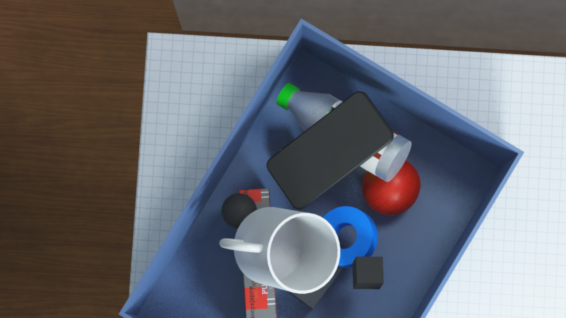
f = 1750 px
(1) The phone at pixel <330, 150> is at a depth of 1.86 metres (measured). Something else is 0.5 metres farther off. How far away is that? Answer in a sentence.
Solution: It works out to 2.36 metres.
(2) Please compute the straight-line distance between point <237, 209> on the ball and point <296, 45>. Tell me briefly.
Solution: 0.2 metres
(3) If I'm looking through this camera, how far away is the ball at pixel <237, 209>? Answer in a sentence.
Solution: The camera is 1.85 metres from the ball at pixel <237, 209>.
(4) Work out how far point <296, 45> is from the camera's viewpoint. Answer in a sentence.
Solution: The depth is 1.92 metres.
